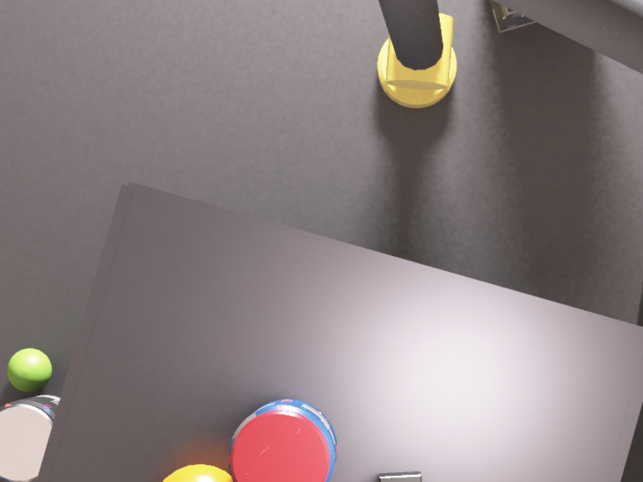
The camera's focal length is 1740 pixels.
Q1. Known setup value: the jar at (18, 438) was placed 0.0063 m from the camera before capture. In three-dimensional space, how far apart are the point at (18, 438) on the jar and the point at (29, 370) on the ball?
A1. 0.12 m

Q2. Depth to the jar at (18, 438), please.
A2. It looks closer to 1.58 m, so I'd double-check that 0.0063 m.

